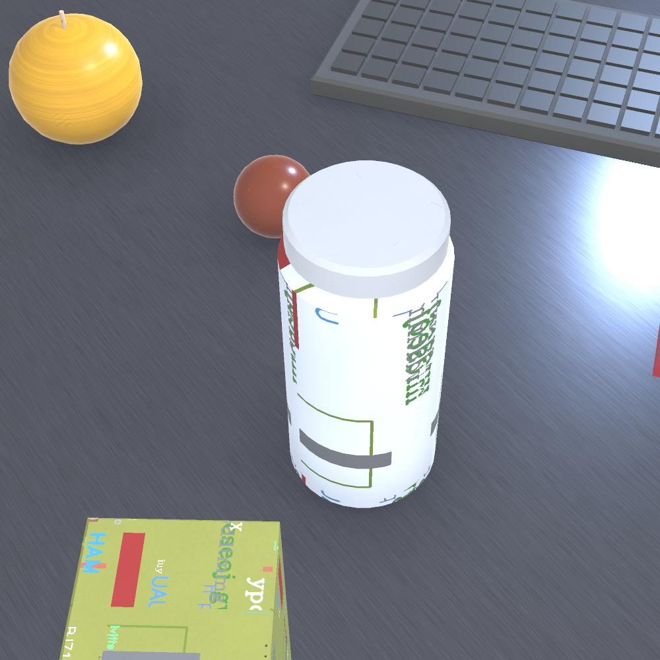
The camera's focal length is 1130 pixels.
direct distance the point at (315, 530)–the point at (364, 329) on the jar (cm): 12.3
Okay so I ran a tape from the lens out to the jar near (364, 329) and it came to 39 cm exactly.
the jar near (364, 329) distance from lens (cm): 39
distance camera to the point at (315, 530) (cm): 47.5
